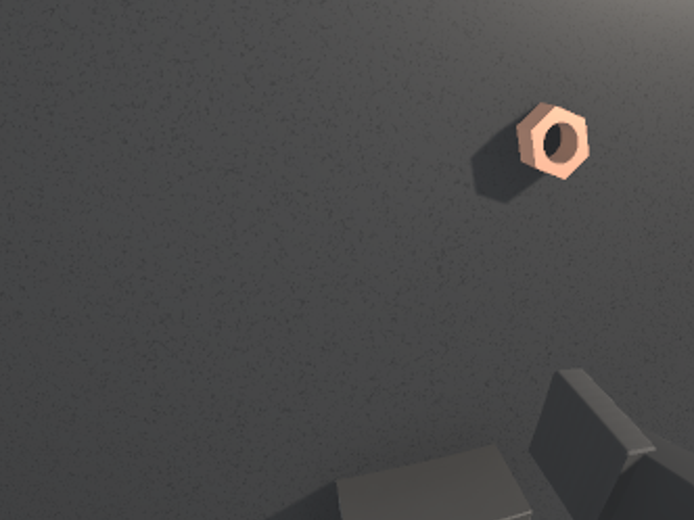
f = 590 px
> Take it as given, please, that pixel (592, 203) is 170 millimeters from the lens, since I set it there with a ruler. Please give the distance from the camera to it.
170 millimeters
